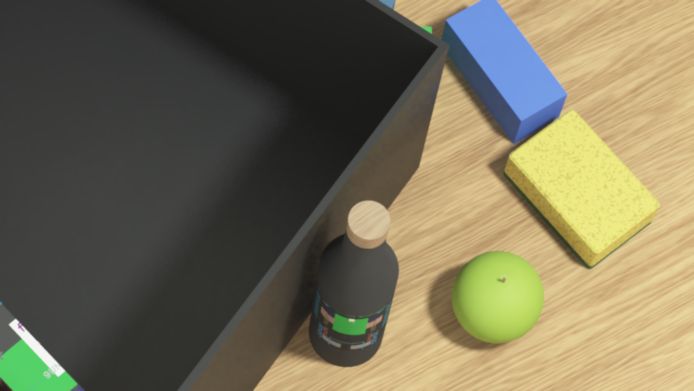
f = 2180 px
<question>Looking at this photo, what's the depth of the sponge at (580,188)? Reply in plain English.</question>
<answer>About 178 cm from the camera.</answer>
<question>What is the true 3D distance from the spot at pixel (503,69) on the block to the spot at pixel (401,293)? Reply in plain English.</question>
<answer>They're about 21 cm apart.</answer>
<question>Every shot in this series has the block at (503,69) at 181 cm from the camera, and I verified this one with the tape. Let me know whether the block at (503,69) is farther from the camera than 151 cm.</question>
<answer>yes</answer>
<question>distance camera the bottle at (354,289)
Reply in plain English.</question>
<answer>The camera is 160 cm from the bottle at (354,289).</answer>
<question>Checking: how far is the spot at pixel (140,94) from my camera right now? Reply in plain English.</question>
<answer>182 cm from the camera.</answer>
